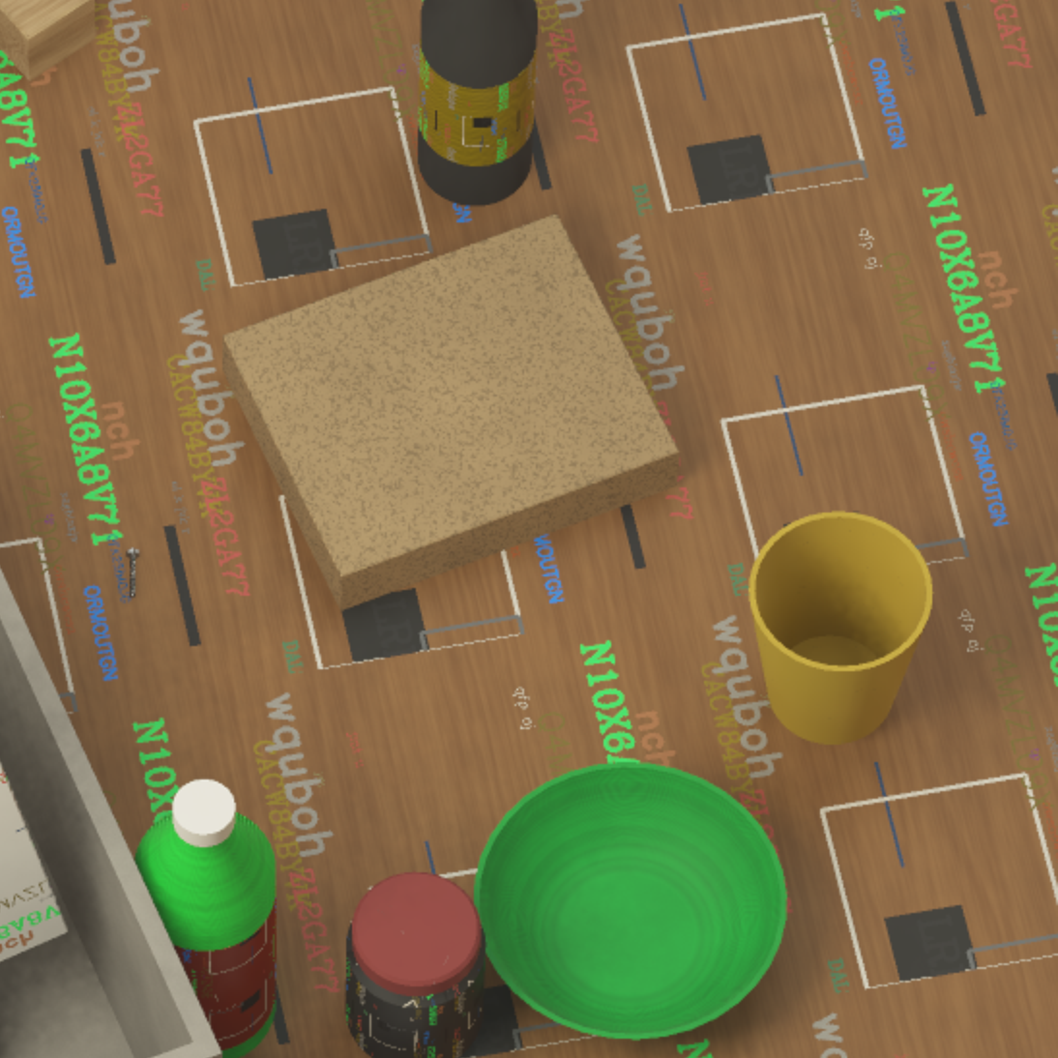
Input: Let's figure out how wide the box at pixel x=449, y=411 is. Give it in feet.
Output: approximately 0.6 feet
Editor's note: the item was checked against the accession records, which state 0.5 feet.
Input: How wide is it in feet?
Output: 0.5 feet
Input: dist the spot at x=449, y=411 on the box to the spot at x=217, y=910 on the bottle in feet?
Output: approximately 1 foot
